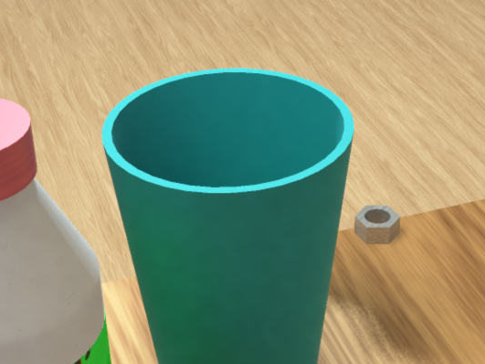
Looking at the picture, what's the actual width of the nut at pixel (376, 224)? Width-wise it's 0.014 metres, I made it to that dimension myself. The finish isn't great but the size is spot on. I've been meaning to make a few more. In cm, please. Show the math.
Physical size = 1.4 cm (given)
Answer: 1.4 cm
